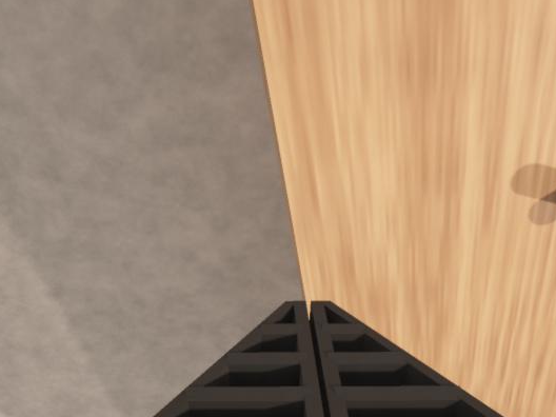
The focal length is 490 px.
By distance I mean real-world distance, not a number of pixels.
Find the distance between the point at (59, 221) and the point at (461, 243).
924 millimeters
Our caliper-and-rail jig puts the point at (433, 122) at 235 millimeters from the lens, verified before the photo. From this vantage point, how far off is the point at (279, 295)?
1161 millimeters
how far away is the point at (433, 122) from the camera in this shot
235 millimeters
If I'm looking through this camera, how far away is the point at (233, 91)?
870 millimeters
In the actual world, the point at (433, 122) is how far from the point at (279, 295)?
960 millimeters
